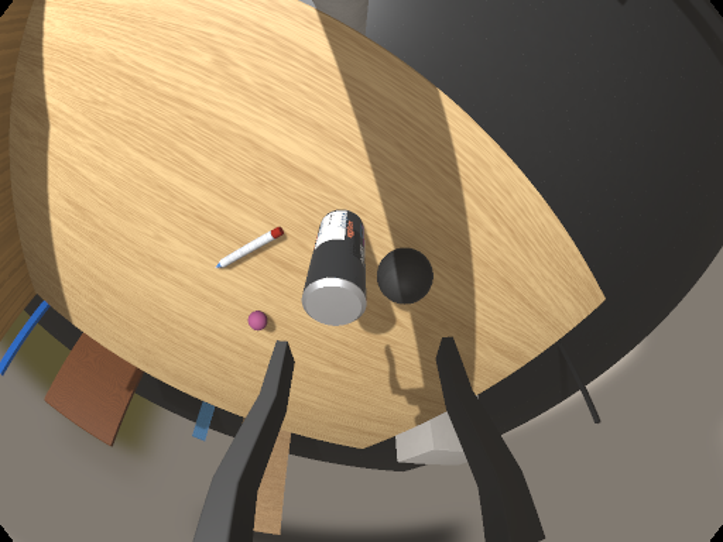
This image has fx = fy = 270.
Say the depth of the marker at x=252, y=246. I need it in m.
0.325 meters.
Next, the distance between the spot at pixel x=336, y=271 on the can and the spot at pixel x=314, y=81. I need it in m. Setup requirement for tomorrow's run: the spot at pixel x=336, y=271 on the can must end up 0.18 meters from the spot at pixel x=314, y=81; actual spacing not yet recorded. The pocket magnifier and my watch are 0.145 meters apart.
0.19 meters.
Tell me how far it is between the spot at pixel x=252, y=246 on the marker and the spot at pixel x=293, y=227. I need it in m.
0.058 meters.
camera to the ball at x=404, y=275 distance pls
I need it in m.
0.293 meters.
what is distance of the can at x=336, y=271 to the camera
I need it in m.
0.212 meters.
